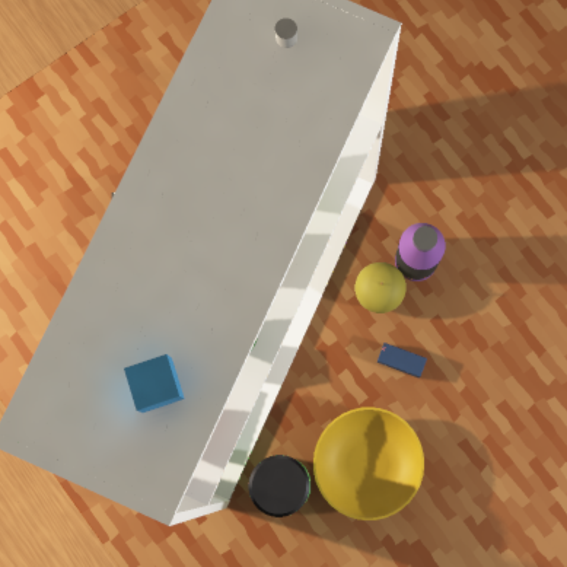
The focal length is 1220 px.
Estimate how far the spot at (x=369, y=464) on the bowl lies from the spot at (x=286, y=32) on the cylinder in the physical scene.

Approx. 713 mm

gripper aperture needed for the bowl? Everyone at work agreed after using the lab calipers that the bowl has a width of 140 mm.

140 mm

